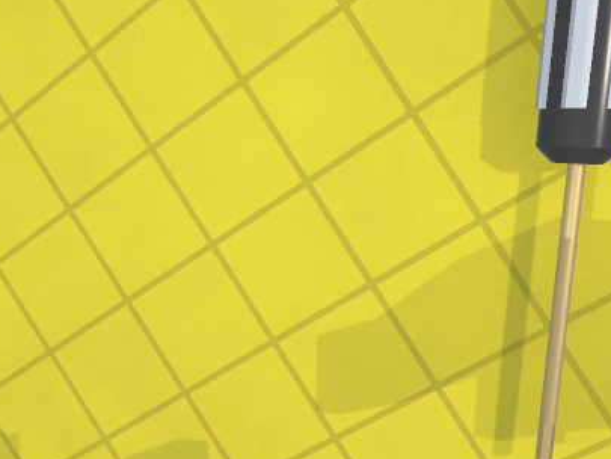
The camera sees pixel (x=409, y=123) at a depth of 15.3 centimetres.
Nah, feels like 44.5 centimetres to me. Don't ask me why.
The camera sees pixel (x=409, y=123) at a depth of 15.3 centimetres.
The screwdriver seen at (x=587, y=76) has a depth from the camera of 13 centimetres.
